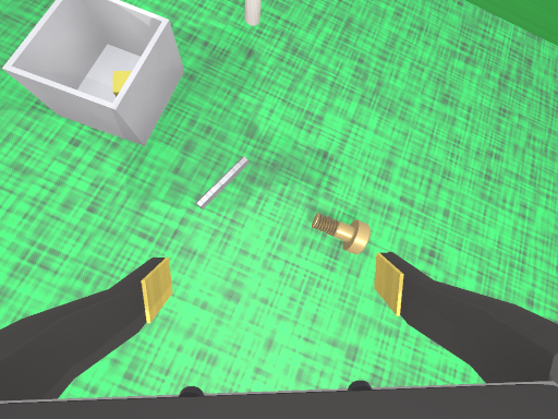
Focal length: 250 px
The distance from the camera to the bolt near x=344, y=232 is 22.3 cm.
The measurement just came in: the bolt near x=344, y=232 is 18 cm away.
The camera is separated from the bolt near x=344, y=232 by 18 cm.
